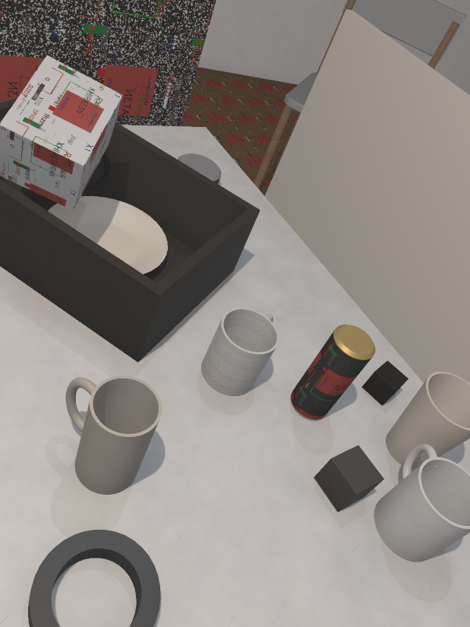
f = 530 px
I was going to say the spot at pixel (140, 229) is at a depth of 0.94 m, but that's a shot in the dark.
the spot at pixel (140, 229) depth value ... 0.825 m
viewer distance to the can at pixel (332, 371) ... 0.625 m
